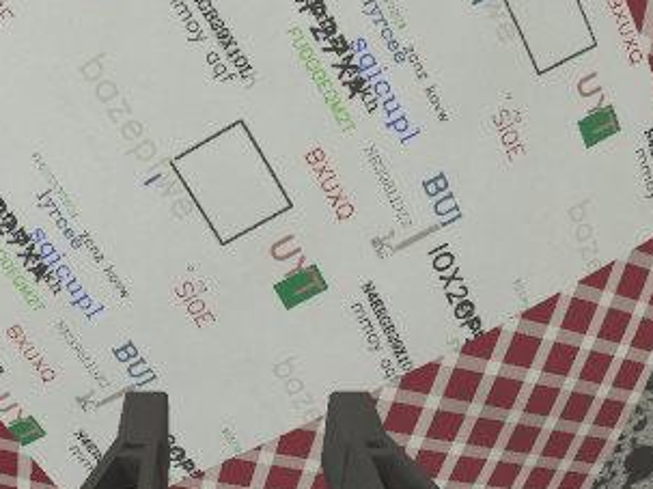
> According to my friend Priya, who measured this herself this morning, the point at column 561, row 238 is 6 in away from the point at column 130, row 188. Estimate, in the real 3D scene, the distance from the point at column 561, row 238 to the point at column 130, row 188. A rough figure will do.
6 in
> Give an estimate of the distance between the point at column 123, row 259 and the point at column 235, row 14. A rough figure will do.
3 in
